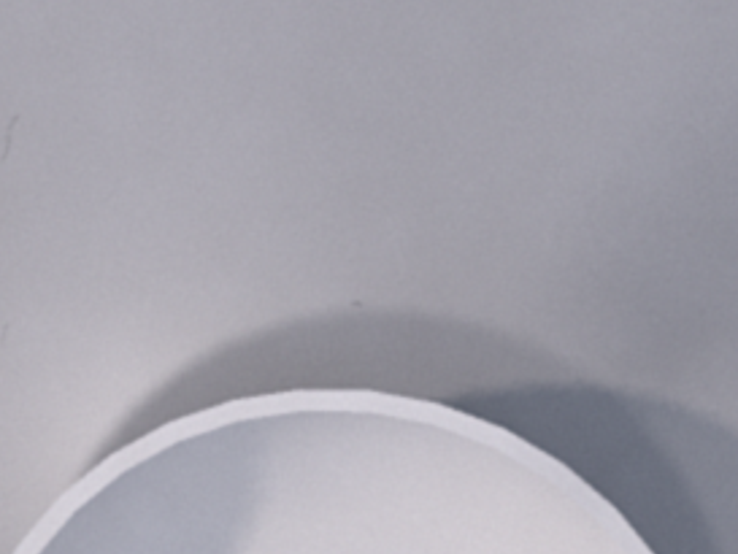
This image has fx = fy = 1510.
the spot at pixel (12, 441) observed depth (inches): 9.7
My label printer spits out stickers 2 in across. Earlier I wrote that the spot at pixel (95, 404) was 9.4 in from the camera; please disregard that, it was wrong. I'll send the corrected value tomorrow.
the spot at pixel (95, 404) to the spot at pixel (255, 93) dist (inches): 2.2
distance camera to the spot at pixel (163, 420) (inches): 9.6
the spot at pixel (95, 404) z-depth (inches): 9.6
